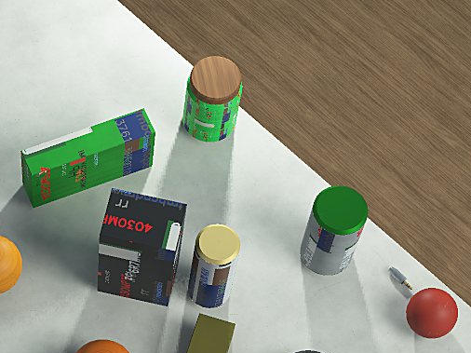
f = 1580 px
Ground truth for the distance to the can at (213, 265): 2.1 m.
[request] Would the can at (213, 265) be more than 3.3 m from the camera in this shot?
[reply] Nope.
